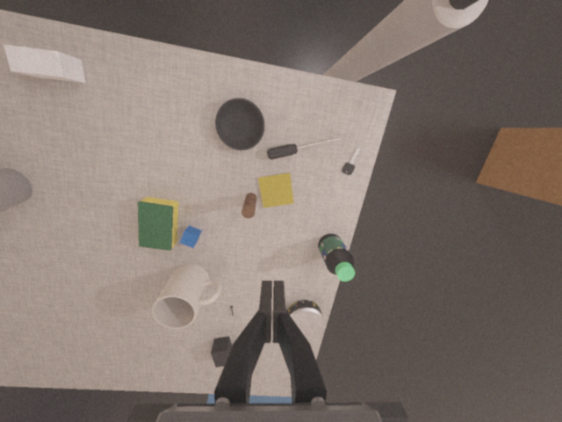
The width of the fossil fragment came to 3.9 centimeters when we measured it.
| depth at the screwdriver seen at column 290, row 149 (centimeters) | 39.4 |
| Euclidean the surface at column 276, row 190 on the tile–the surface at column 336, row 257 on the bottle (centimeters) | 16.6 |
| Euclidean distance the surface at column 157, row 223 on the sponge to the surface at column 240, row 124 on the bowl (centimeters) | 23.2 |
